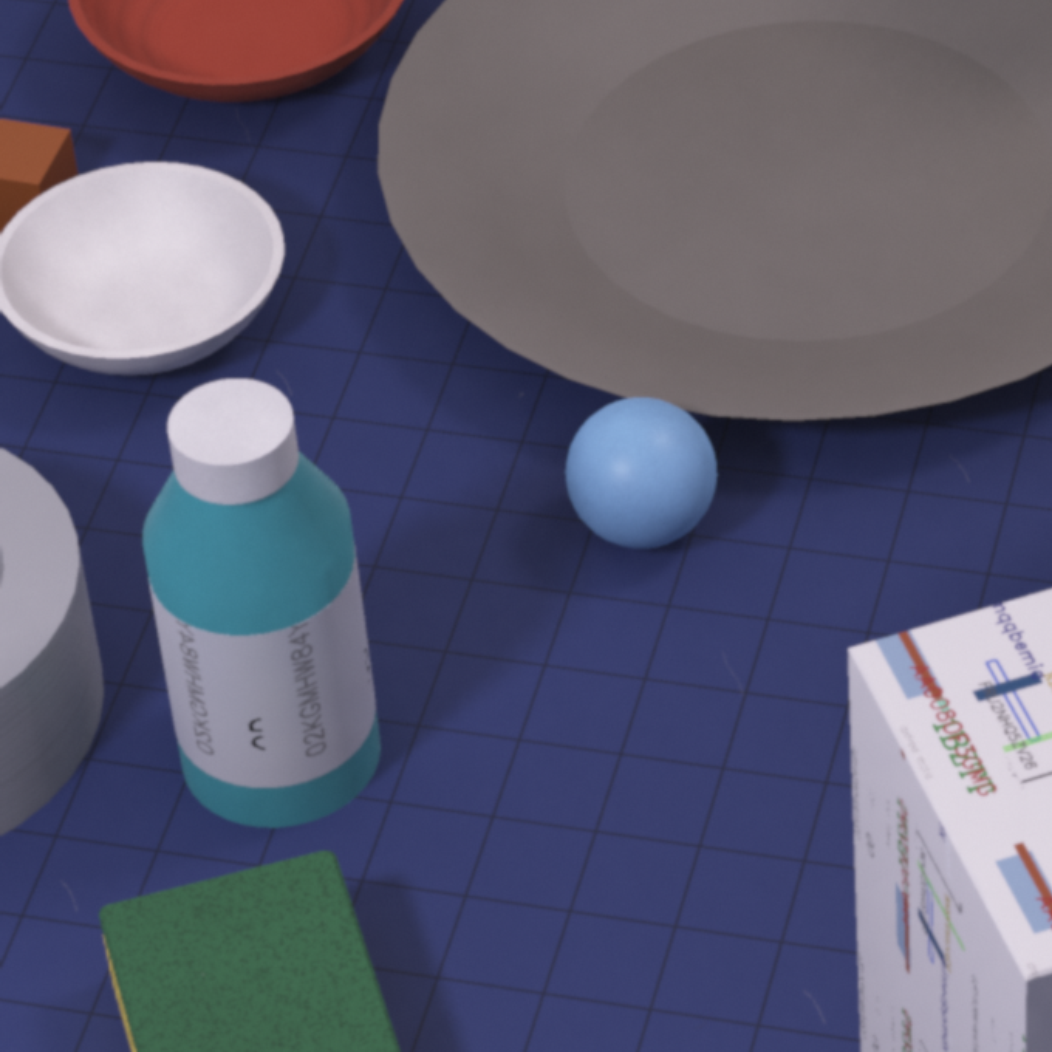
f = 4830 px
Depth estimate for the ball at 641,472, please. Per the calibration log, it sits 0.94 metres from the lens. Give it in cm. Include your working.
Depth = 94.0 cm (as stated)
No estimate is needed, so the answer is 94.0 cm.
